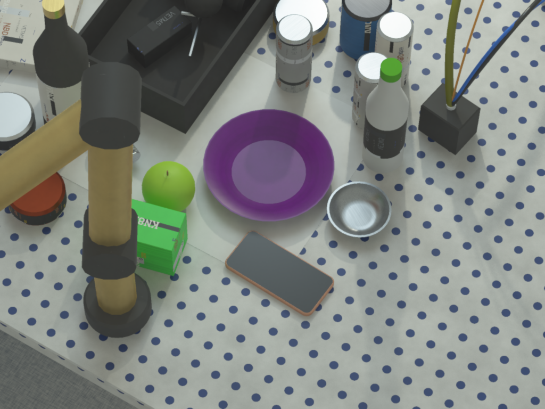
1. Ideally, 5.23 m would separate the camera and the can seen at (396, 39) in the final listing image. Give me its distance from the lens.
3.01 m
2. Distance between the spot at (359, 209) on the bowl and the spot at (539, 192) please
0.26 m
